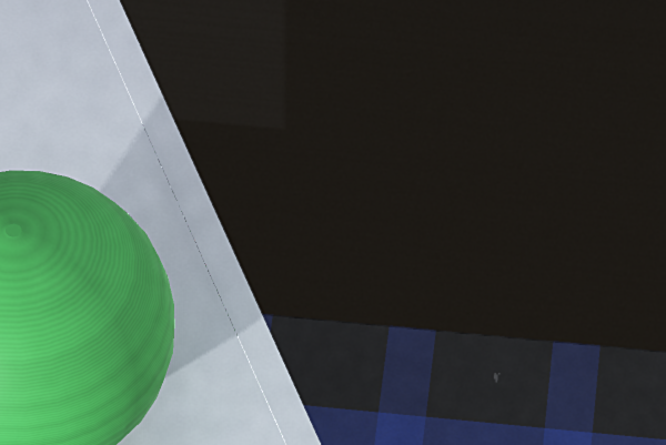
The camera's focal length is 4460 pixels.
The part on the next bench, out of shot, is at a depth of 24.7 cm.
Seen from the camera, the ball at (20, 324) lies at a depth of 93 cm.
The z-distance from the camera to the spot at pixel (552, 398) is 126.7 cm.
